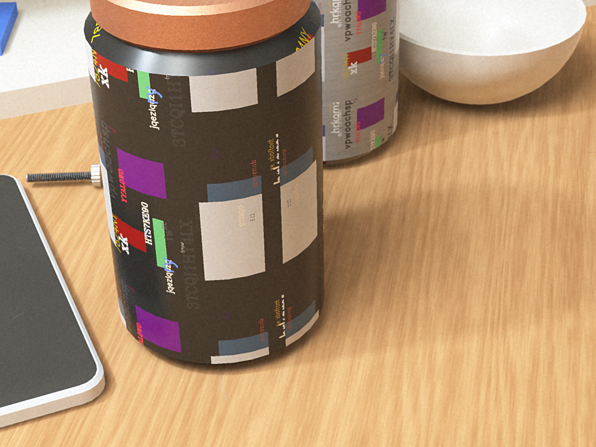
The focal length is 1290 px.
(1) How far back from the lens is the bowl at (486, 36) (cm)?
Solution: Approximately 63.4 centimeters
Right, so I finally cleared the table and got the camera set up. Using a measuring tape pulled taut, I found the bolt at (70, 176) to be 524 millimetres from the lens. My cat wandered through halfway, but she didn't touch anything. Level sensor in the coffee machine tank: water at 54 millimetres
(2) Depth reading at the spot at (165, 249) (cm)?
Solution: Approximately 40.3 centimeters
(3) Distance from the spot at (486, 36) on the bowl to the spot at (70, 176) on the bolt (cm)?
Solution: Approximately 21.4 centimeters
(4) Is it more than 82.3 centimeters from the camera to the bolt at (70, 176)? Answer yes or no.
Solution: No
